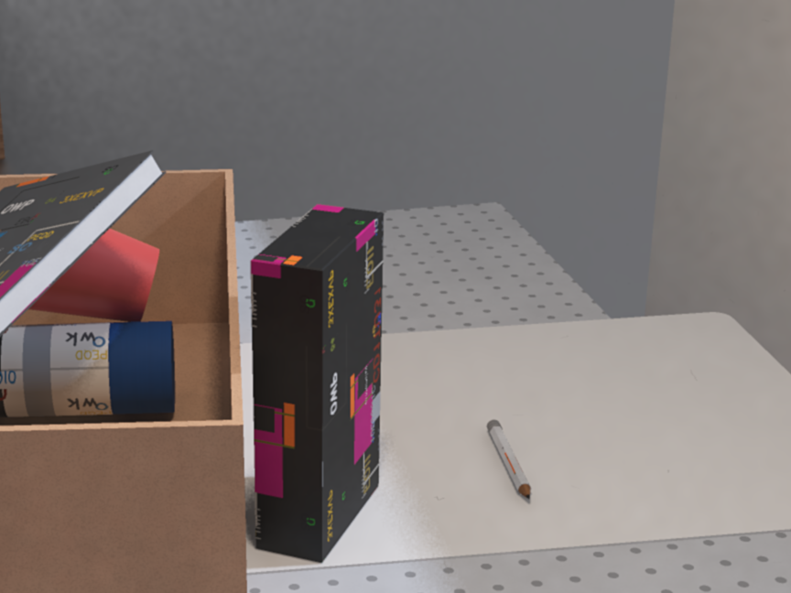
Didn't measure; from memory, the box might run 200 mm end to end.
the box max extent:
196 mm.
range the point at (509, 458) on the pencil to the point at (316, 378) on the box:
190 mm.
